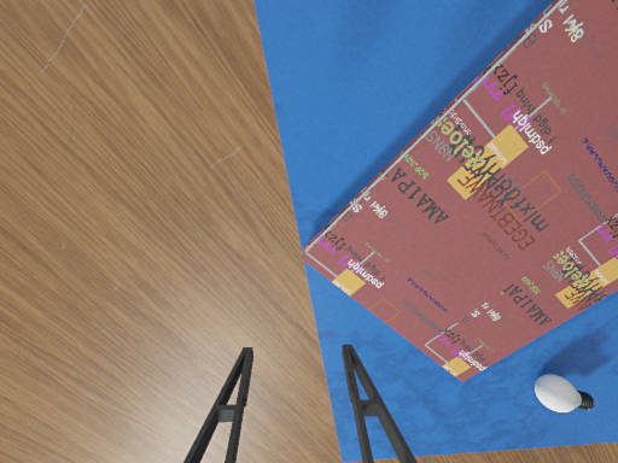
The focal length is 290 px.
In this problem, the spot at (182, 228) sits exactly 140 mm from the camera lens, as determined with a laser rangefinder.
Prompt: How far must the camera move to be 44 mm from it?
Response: 96 mm

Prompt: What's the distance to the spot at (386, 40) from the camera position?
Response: 106 mm

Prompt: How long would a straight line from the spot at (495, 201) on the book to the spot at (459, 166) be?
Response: 24 mm

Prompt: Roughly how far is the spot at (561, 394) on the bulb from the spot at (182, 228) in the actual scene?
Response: 223 mm

